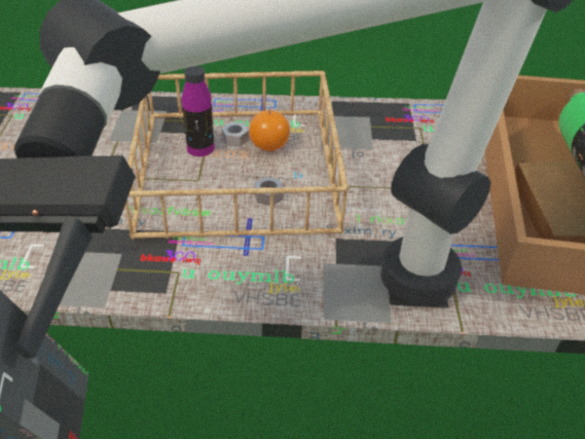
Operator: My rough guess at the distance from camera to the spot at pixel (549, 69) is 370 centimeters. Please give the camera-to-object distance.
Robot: roughly 284 centimeters
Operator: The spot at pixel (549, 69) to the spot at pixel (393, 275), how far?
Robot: roughly 239 centimeters
